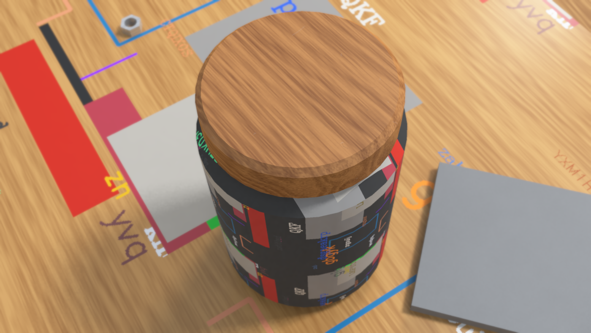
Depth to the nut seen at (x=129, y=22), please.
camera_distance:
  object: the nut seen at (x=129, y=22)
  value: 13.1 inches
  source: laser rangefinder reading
13.1 inches
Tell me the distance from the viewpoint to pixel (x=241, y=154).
around 6.7 inches
